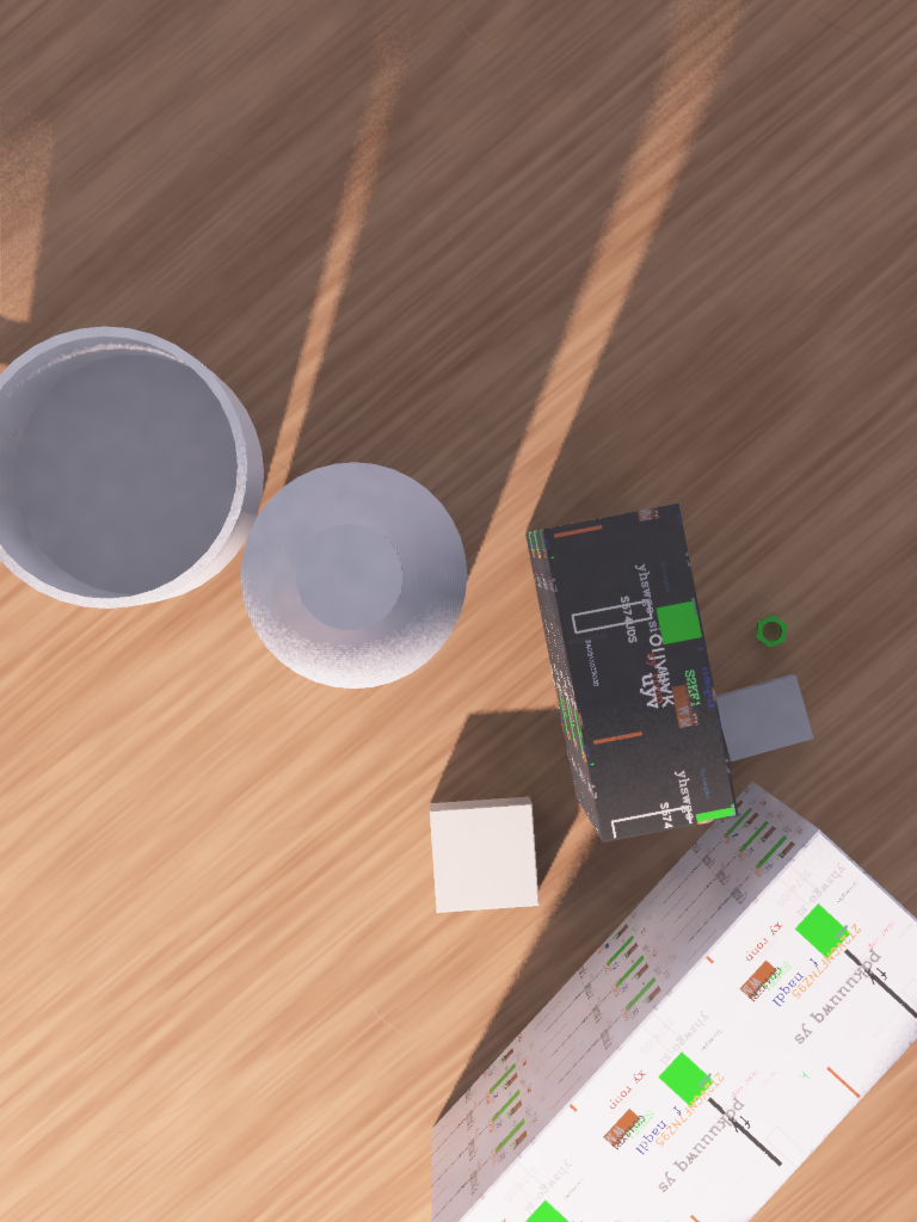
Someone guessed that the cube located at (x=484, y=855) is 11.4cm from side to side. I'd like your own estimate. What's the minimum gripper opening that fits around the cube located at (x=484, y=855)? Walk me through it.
Distance: about 117.1 cm
Edges: (434, 858), (534, 851)
Span in the image = sqrt((534 - 434)^2 + (858 - 851)^2) = 100 px
Focal length: about 3560 px
Real span = distance * span in the image / focal length = 117.1 * 100 / 3560 = 3.3 cm
